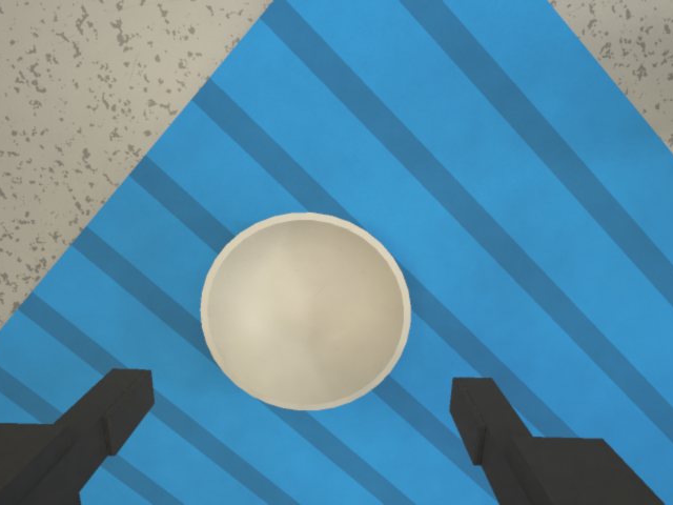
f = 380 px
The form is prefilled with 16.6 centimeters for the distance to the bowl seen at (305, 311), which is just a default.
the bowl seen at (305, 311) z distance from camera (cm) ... 19.5
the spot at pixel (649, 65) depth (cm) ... 17.6
